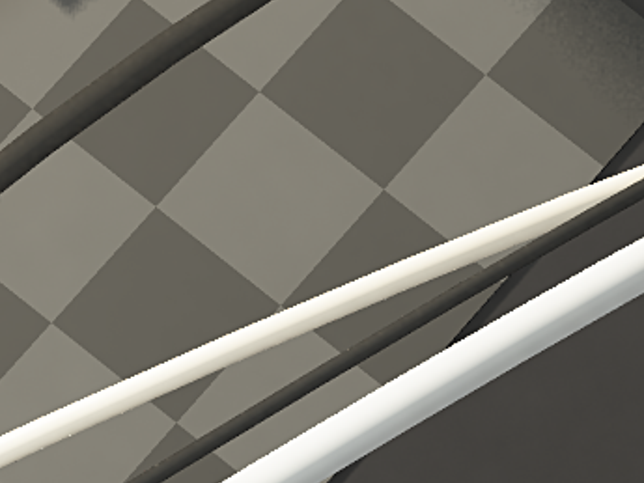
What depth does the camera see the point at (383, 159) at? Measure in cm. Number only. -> 153
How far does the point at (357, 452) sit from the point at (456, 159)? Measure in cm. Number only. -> 22
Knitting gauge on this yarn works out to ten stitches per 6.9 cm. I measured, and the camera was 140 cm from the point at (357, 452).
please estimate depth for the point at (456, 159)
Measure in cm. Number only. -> 163
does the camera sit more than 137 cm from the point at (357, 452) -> Yes.
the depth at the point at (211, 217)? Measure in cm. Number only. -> 162
